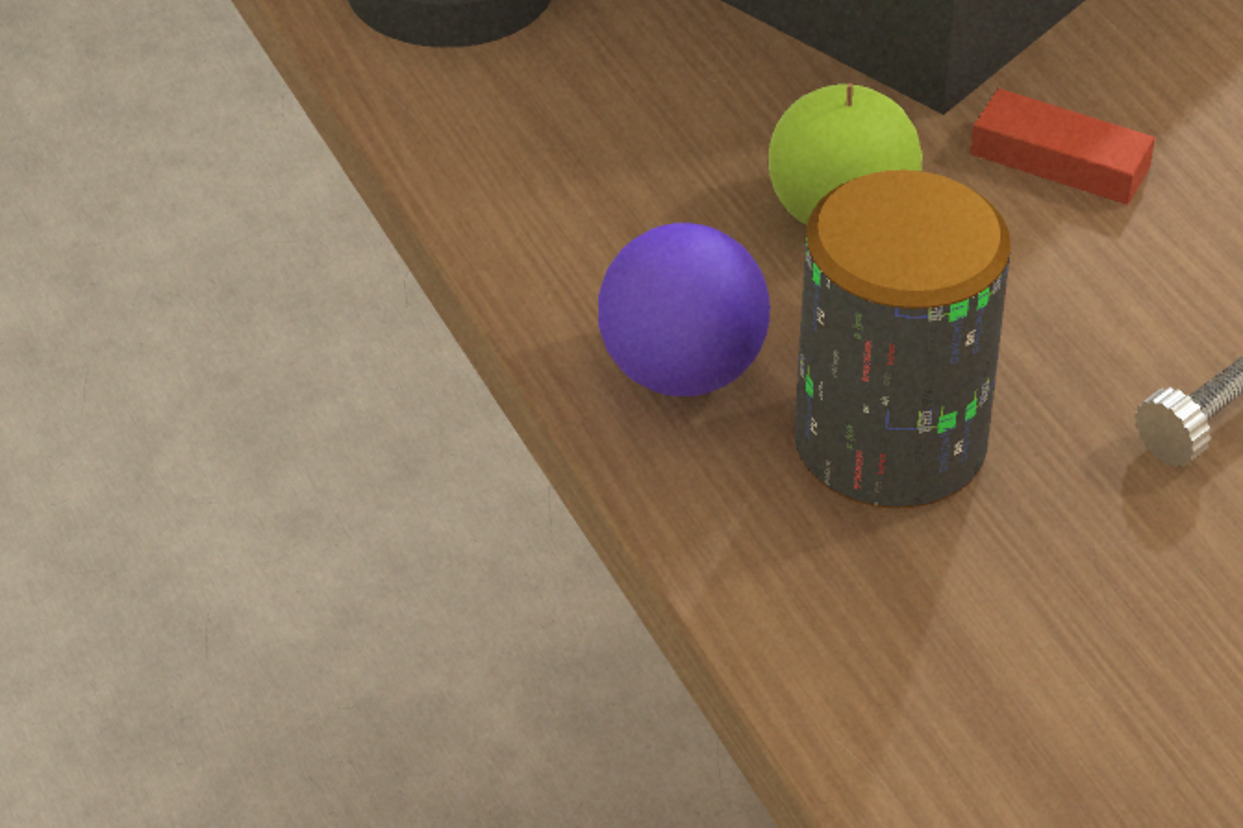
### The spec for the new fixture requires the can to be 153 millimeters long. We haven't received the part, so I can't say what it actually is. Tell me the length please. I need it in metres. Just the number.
0.126

